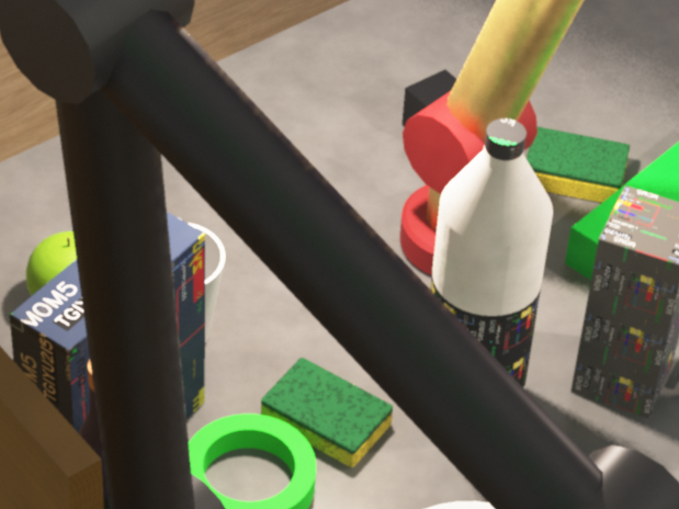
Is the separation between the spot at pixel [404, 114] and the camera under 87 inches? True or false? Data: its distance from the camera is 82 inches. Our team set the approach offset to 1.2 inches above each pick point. True.
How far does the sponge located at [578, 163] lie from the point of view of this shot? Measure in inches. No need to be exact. 80
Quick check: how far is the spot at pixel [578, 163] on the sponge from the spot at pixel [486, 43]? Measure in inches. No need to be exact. 12
